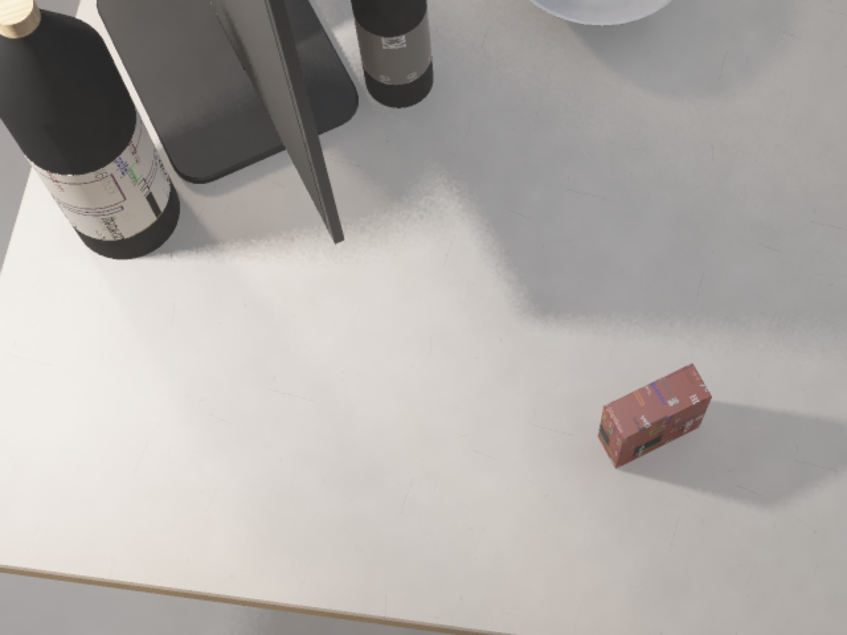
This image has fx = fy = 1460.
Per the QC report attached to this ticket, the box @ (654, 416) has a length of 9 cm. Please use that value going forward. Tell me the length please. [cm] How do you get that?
True span ~ 9.0 cm (from the question)
Answer: 9.0 cm
